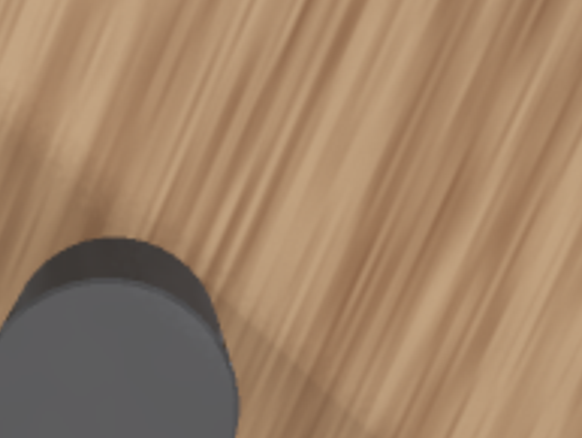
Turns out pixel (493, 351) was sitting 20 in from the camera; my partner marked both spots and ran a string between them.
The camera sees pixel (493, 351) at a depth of 20 in.
